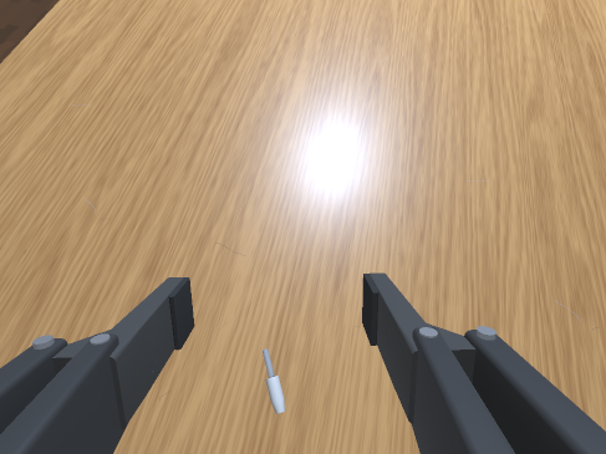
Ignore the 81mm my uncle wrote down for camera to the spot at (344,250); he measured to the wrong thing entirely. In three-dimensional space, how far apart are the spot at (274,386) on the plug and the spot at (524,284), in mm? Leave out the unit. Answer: 196
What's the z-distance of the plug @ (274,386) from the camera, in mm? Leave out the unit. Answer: 214
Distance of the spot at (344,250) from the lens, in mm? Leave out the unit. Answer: 266
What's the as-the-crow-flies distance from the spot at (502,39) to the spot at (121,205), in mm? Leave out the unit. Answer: 433
